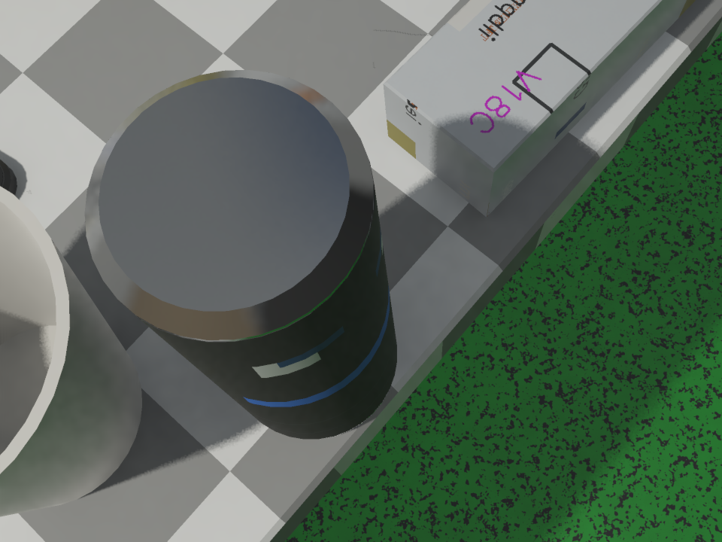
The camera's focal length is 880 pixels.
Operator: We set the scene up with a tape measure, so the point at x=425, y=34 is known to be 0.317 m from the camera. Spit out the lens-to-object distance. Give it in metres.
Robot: 0.317
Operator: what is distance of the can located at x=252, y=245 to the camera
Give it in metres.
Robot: 0.152
